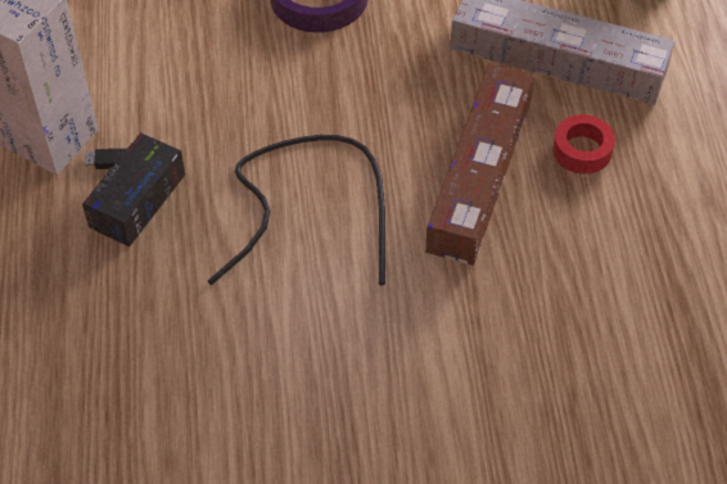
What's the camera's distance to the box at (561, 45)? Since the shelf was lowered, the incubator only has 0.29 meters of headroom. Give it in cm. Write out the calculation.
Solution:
Actual size ≈ 5.9 cm
Edge pixels: (551, 76), (568, 13)
Apparent size = sqrt((568 - 551)^2 + (76 - 13)^2) = 65 px
Focal length ≈ 1420 px
Depth = focal length * actual size / apparent size = 1420 * 5.9 / 65 = 128.9 cm
